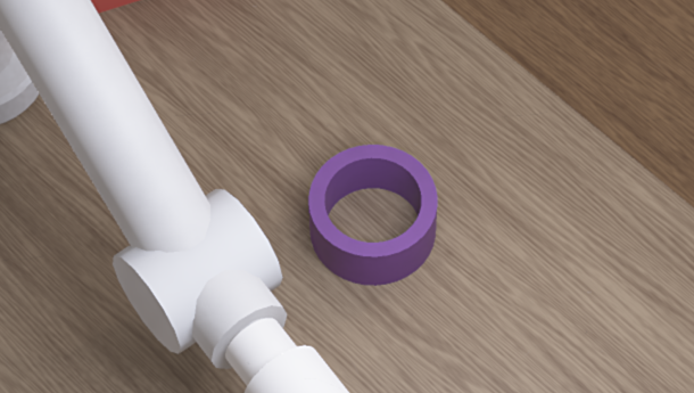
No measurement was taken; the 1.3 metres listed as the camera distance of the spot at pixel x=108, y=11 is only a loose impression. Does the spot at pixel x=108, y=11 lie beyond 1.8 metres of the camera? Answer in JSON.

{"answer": true}

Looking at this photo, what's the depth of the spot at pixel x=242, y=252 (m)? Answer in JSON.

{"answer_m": 1.86}

